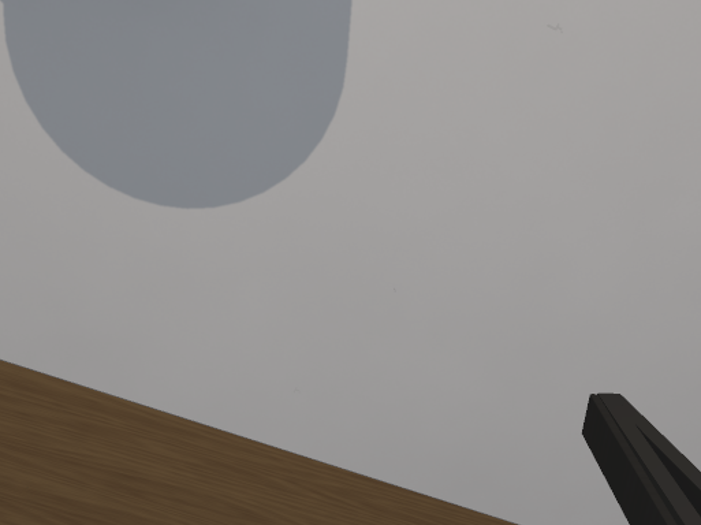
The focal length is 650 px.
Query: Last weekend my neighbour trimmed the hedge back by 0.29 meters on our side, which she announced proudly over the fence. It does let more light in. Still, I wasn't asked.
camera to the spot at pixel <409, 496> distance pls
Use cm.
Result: 132.7 cm
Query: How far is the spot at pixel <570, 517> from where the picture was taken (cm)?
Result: 23.6 cm
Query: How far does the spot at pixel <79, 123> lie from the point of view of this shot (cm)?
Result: 16.9 cm
